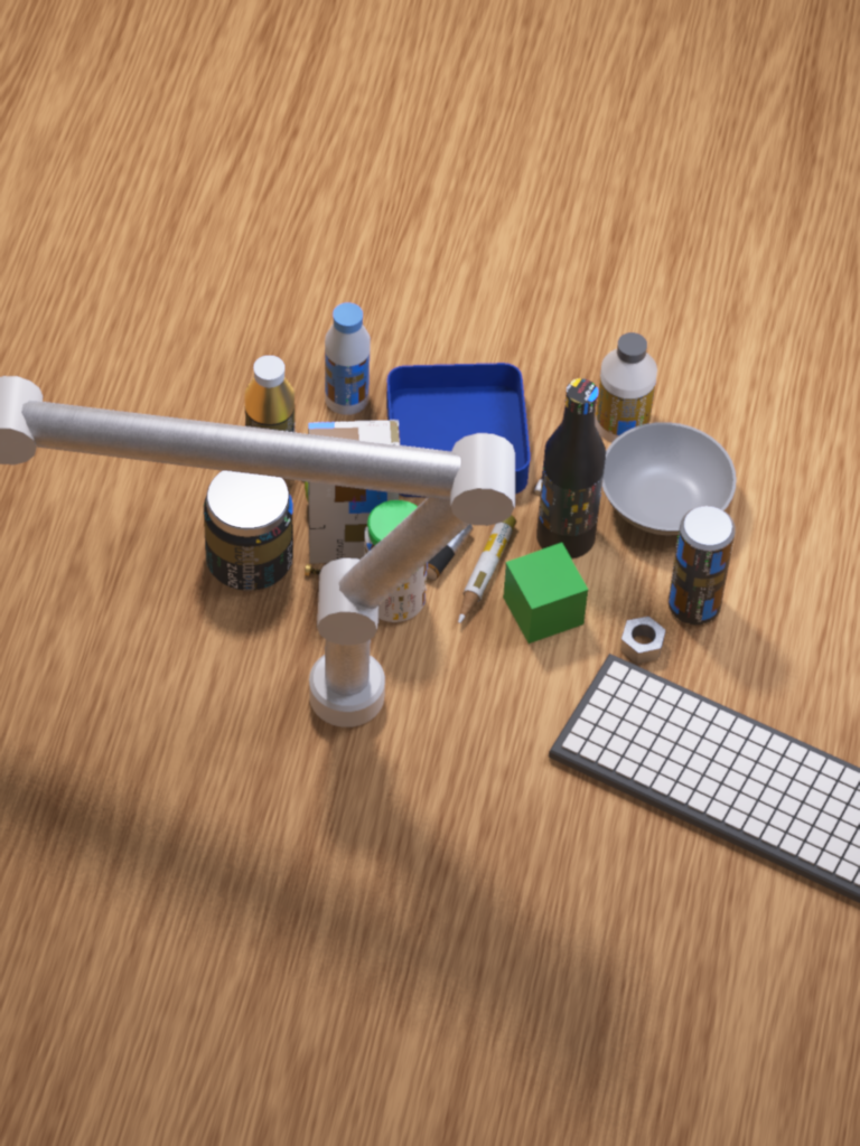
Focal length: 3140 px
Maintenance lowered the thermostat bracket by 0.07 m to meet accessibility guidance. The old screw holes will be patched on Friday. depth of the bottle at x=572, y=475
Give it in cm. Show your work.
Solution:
Actual size ≈ 5.7 cm
Endpoints: (543, 465), (603, 471)
Apparent size = √((603 - 543)² + (471 - 465)²) = 60 px
Distance from the camera = focal length × actual size / apparent size = 3140 × 5.7 / 60 = 298.3 cm
